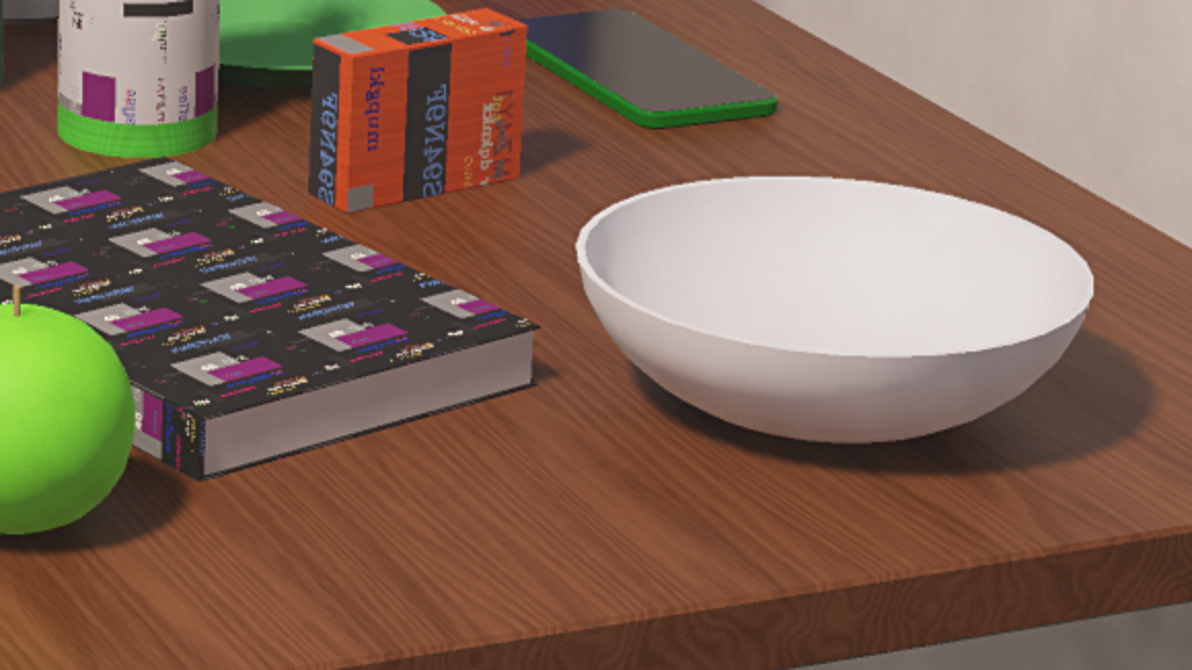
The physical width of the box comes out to 0.1 m.
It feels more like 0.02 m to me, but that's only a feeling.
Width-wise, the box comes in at 0.1 m.
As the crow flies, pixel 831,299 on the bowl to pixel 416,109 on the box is 0.21 m.
